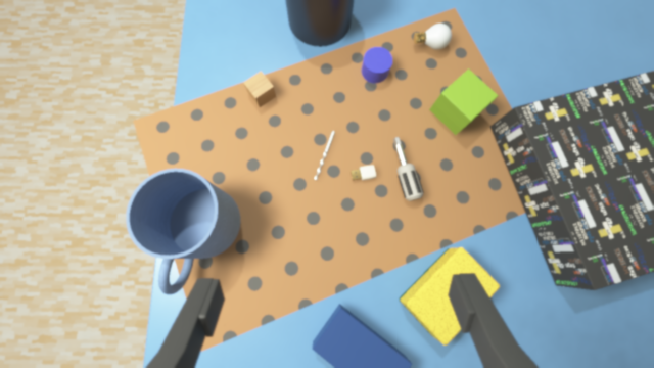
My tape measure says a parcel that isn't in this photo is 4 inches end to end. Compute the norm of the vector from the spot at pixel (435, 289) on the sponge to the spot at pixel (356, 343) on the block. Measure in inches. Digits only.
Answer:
4
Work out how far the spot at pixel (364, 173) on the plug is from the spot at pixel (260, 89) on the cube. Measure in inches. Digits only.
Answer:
7
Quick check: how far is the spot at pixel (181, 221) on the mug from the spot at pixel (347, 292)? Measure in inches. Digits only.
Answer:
9
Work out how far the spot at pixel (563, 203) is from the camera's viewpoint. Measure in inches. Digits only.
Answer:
14
